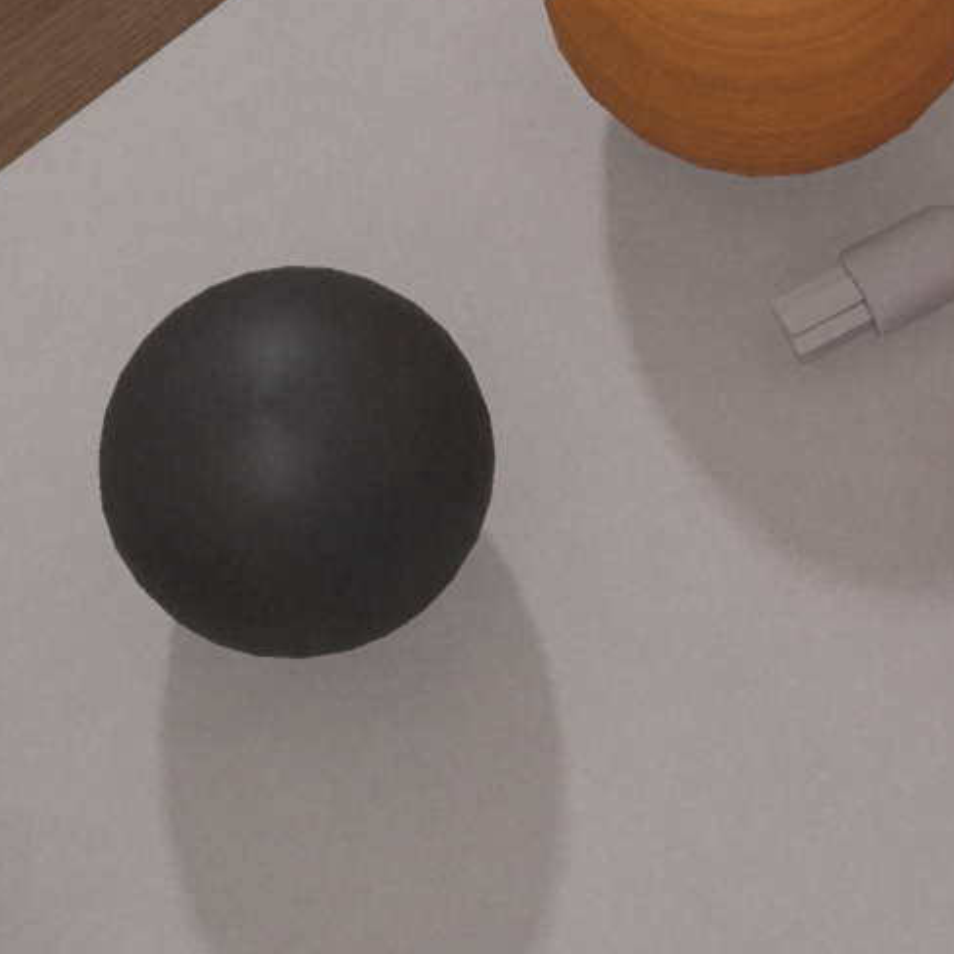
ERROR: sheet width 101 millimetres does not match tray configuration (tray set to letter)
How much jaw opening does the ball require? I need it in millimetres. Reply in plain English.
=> My estimate is 65 millimetres.
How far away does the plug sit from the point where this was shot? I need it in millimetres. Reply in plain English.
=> About 575 millimetres.
